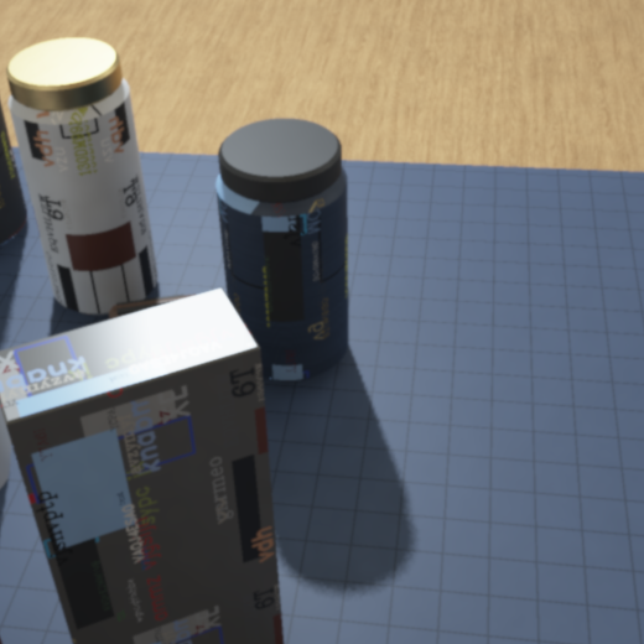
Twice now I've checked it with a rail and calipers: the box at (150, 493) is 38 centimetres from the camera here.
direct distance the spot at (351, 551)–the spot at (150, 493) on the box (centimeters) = 16
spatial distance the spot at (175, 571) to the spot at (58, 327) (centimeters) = 29
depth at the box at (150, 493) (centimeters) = 38
